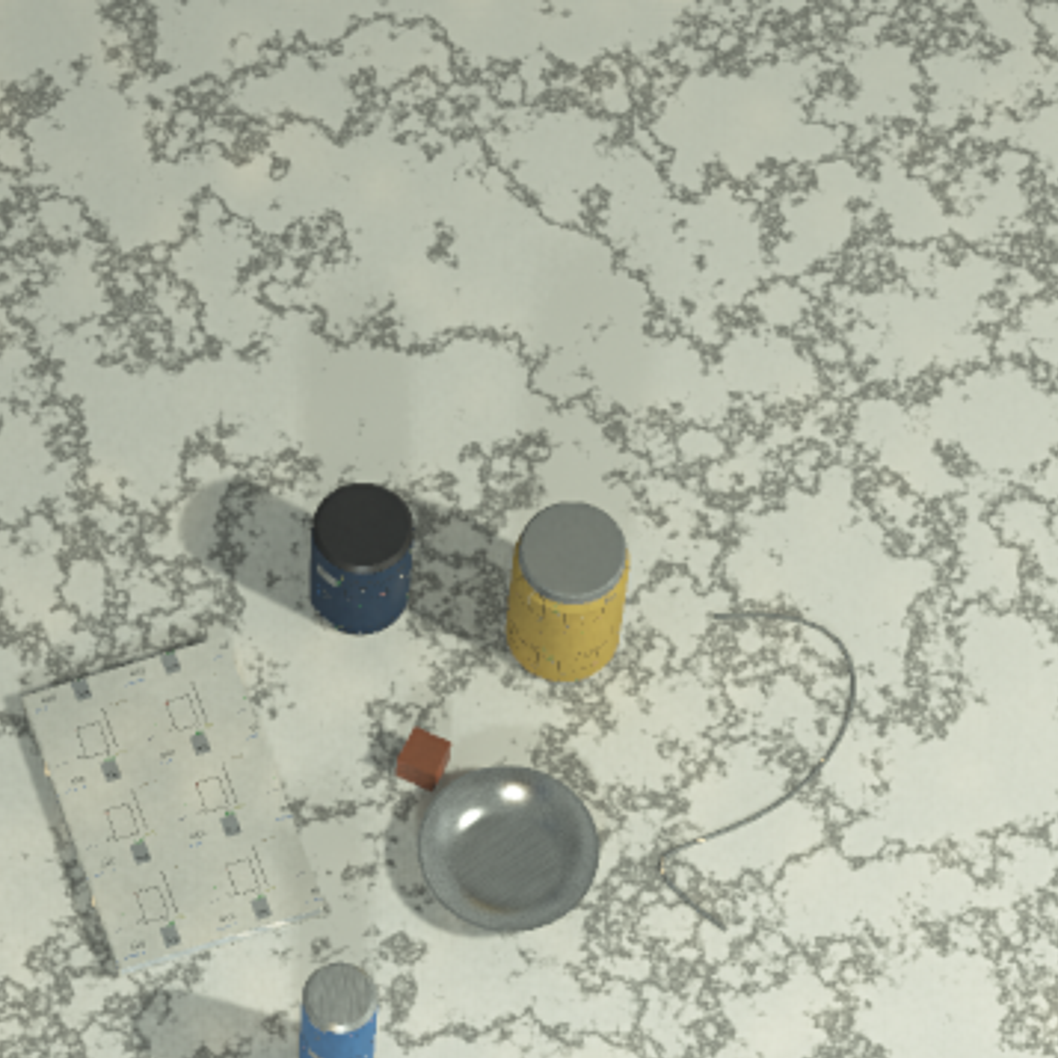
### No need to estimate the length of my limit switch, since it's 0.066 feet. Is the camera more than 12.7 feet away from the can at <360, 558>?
yes

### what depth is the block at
That's 15.4 feet.

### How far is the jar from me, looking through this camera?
Its depth is about 15.2 feet.

